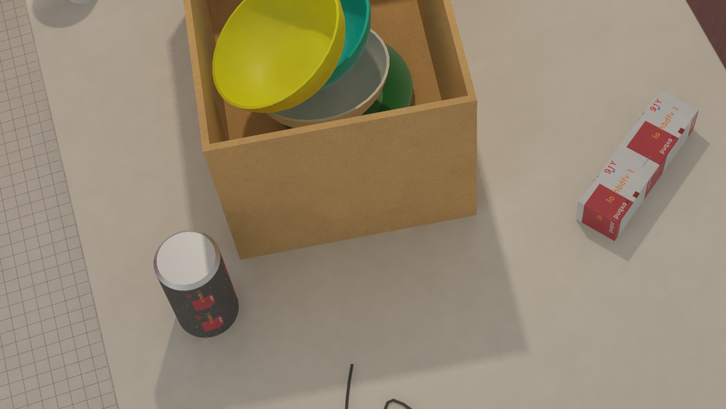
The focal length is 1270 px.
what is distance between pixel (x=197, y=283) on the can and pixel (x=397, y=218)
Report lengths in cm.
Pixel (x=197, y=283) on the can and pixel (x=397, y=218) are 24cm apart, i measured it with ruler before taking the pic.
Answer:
24cm
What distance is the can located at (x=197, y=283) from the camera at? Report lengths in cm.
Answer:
121cm from the camera.
